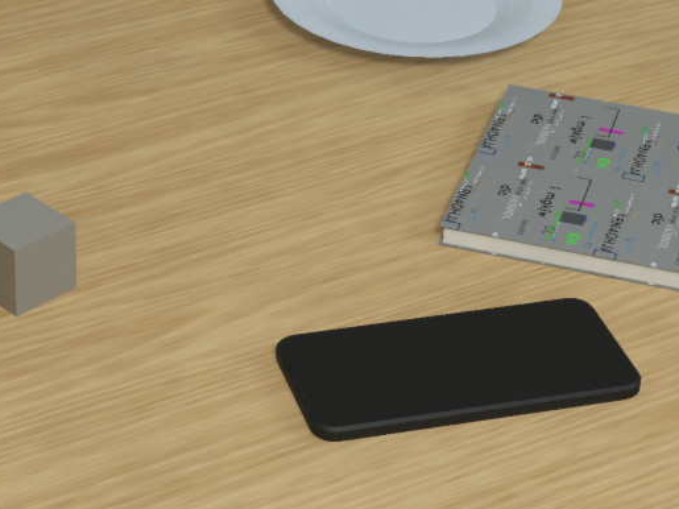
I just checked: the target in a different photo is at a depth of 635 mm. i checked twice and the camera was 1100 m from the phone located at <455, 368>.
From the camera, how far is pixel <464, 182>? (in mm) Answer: 1182 mm
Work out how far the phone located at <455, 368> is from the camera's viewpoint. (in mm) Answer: 1100 m can't be right. It looks like about 1053 mm.
